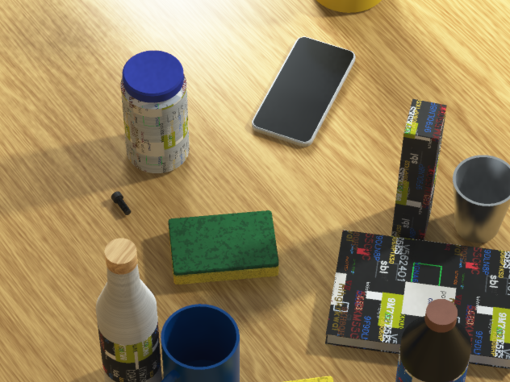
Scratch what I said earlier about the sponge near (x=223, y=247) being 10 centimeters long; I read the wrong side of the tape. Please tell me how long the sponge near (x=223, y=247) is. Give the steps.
Depth ≈ 186.4 cm
Endpoints: (171, 251), (275, 242)
Apparent size = √((275 - 171)² + (251 - 242)²) = 104 px
Focal length ≈ 1710 px
Actual size = depth · apparent size / focal length = 186.4 · 104 / 1710 = 11.3 cm
